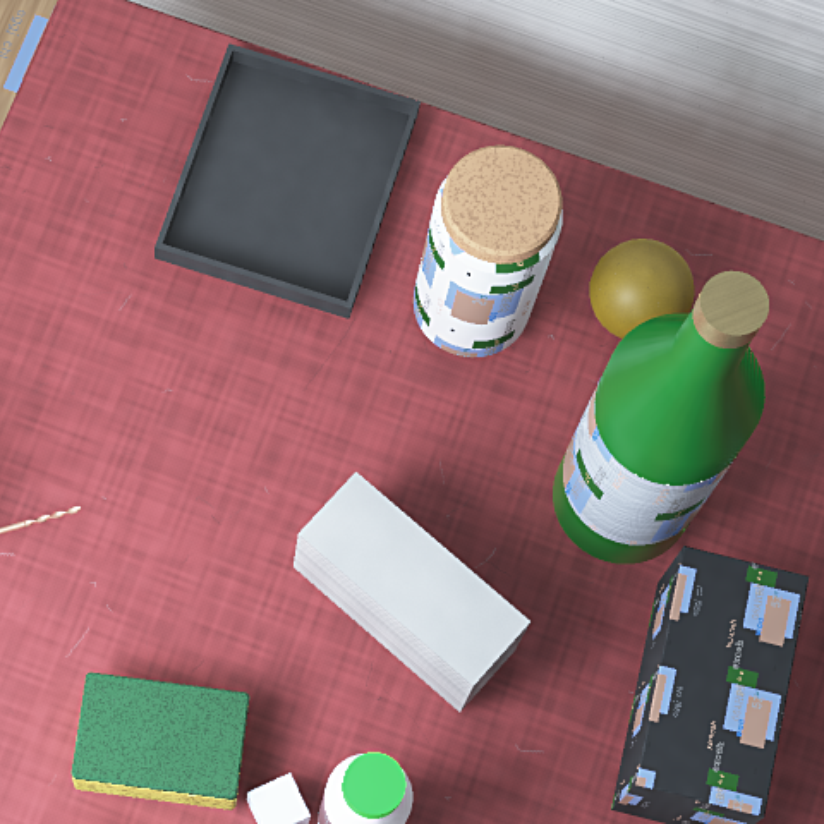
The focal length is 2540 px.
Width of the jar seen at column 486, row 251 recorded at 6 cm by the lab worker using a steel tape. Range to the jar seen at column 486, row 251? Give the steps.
Real size = 6.0 cm (as stated)
Edge pixels: (428, 231), (544, 270)
Apparent size = √((544 - 428)² + (270 - 231)²) = 122 px
Depth = focal length × real size / apparent size = 2540 × 6.0 / 122 = 124.9 cm
